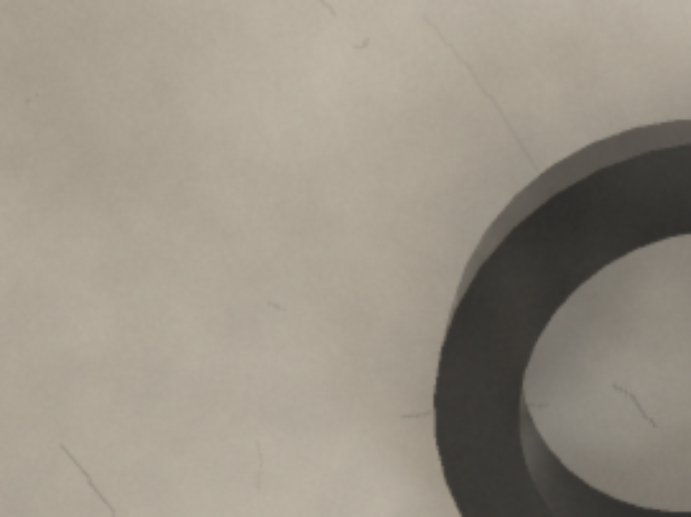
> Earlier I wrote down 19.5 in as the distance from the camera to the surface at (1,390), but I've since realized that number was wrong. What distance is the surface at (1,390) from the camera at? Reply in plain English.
8.3 in from the camera.
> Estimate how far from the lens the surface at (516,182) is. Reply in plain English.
Somewhere near 6.6 in.
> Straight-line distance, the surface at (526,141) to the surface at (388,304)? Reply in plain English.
Roughly 1.9 in.
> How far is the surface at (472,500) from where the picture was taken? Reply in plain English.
Close to 6.6 in.
